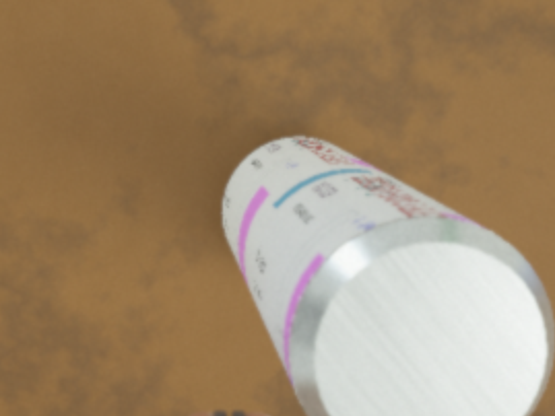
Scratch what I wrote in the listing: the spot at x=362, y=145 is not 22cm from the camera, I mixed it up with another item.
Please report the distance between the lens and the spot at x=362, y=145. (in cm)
29.2
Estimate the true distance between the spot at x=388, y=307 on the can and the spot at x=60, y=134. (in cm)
15.5
